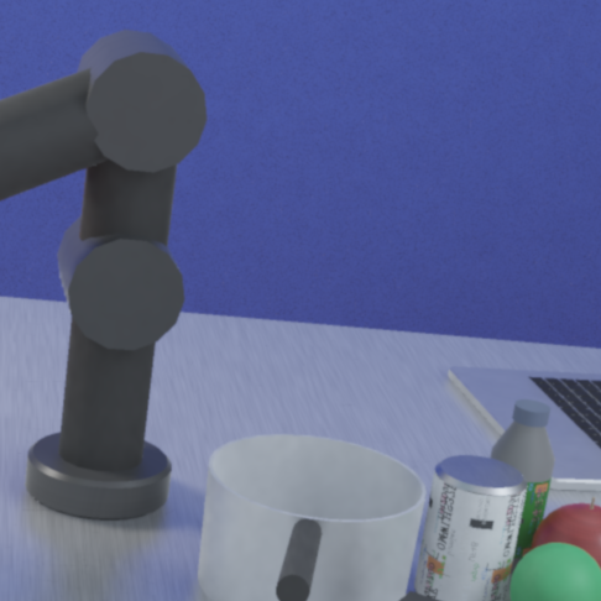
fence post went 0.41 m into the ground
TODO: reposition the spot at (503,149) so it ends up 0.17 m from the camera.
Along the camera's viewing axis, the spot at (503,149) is 3.98 m out.
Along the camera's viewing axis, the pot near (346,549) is 1.27 m out.
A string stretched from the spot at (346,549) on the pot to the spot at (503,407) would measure 0.58 m.
